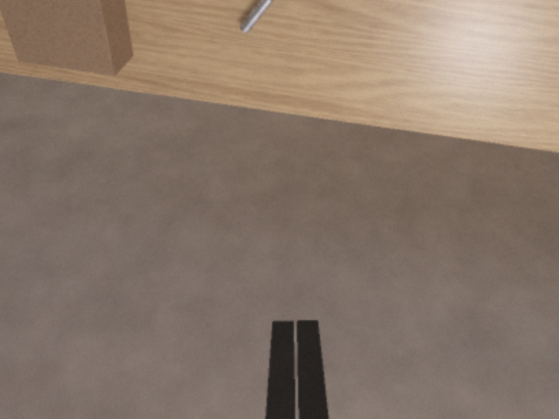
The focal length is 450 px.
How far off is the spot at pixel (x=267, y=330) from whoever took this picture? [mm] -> 561 mm
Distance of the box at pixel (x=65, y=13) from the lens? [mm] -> 292 mm
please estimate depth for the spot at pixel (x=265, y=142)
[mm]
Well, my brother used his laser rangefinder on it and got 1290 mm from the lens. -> 1290 mm
